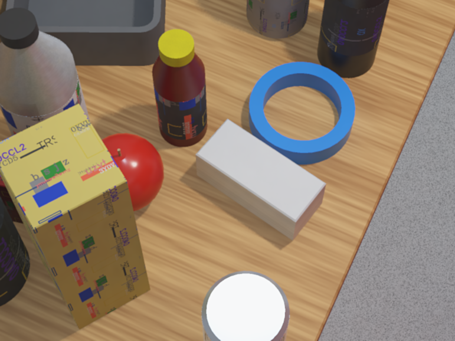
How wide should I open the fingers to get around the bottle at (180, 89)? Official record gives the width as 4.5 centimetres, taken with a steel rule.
4.5 centimetres
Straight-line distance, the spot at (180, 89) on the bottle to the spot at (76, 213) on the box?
~20.6 centimetres
